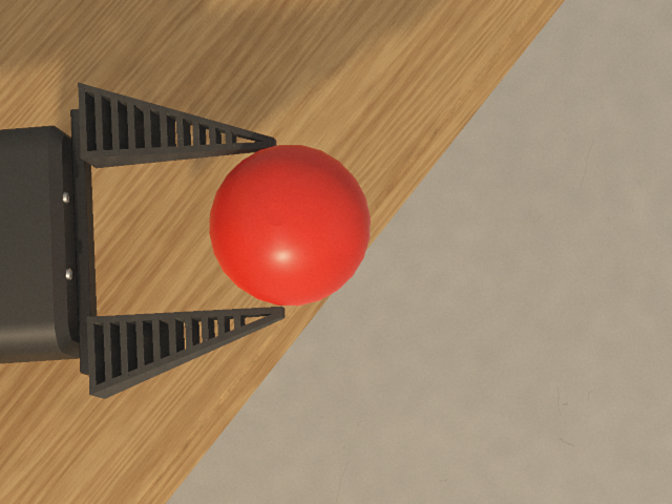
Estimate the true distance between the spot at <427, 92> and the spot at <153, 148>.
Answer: 23.1 cm
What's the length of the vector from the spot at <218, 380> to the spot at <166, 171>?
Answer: 12.5 cm
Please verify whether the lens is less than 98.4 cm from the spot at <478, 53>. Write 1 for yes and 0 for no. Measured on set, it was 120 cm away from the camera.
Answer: 0
